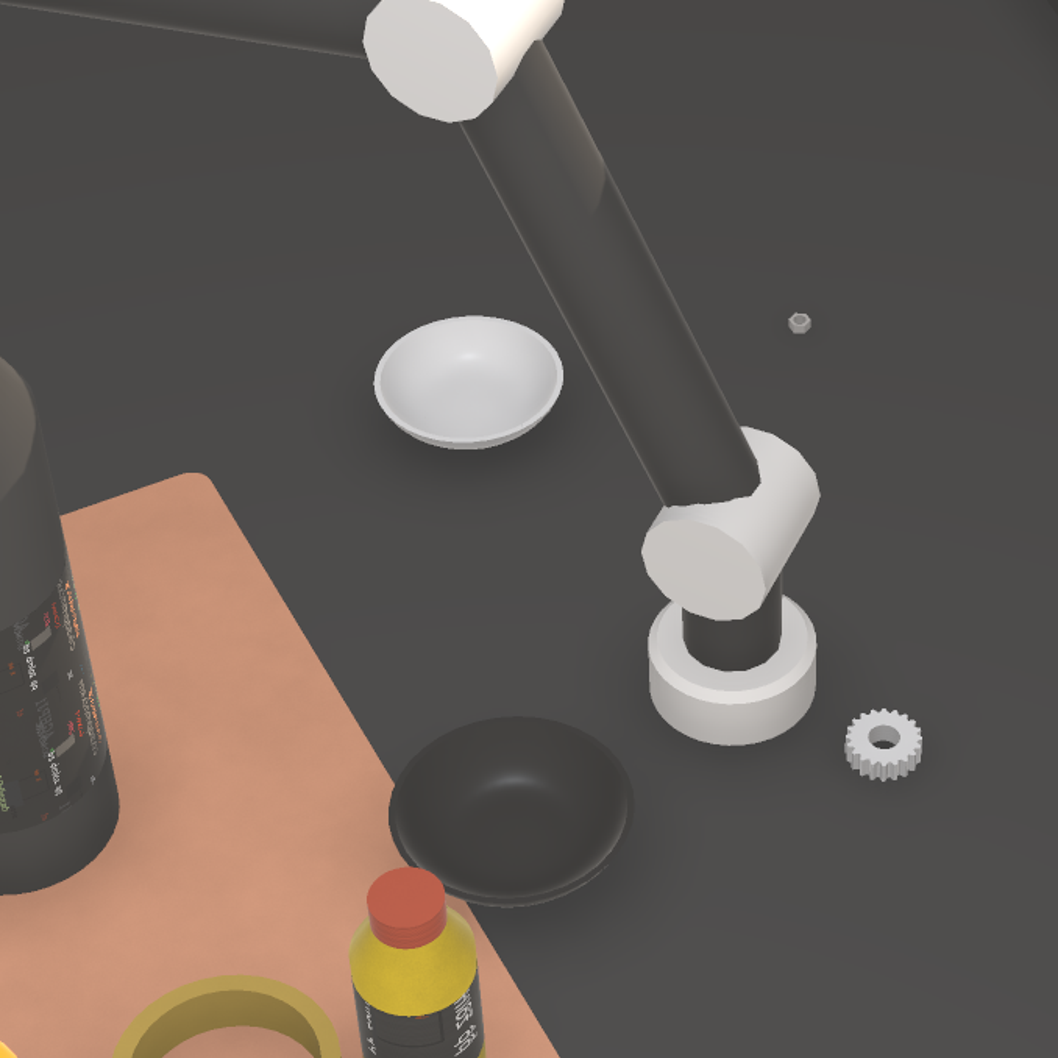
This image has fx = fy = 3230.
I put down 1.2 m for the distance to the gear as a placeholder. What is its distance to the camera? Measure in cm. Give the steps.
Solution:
True size ≈ 3.3 cm
Edge pixels: (846, 745), (921, 745)
Size in pixels = 921 - 846 = 75 px
Distance from the camera = focal length × true size / size in pixels = 3230 × 3.3 / 75 = 142.1 cm
